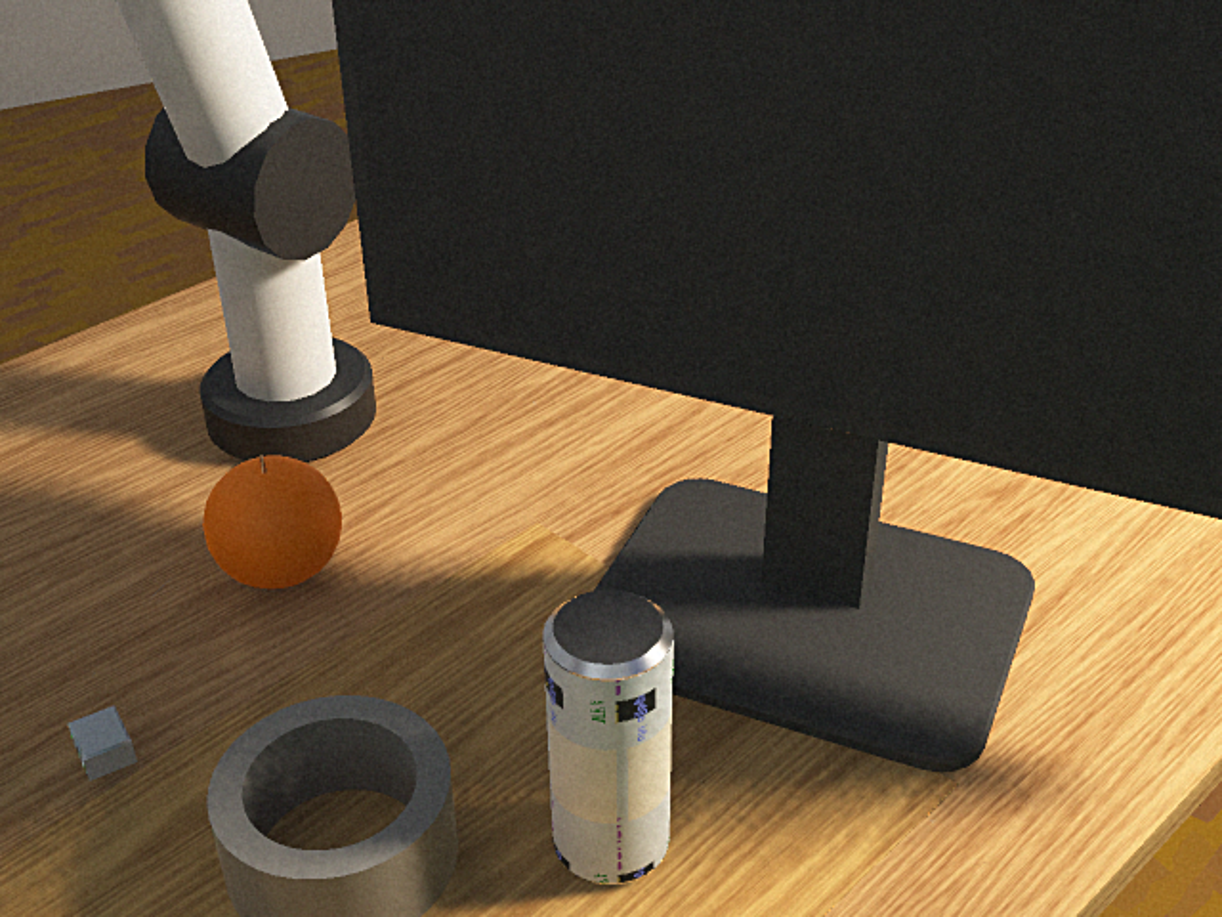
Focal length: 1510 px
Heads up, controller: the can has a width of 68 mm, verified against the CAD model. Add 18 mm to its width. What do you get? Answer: 86 mm
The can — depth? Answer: 816 mm
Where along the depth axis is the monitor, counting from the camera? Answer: 925 mm
